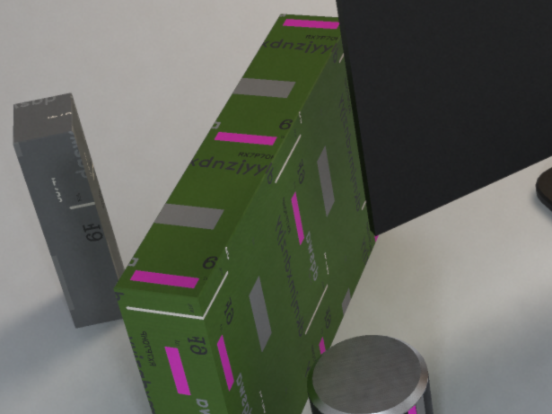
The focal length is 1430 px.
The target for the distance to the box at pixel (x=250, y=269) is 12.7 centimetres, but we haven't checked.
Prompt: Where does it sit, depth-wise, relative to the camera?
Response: 87.8 centimetres

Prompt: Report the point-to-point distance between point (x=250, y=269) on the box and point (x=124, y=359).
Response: 22.5 centimetres

